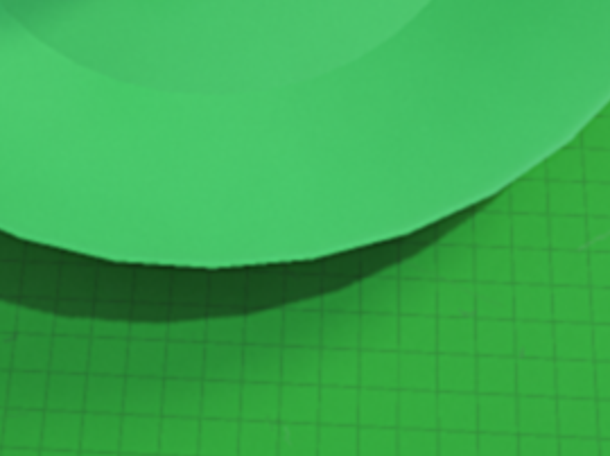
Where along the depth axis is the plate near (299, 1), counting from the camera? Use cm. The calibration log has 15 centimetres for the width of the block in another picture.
approximately 26.4 centimeters
